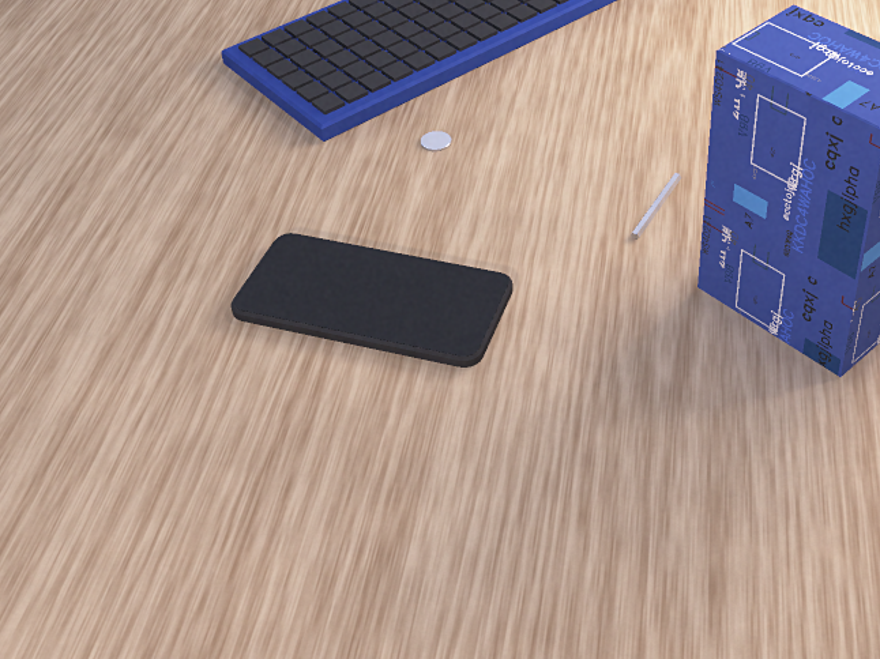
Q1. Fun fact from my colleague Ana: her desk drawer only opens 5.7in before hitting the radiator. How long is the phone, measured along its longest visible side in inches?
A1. 5.8in

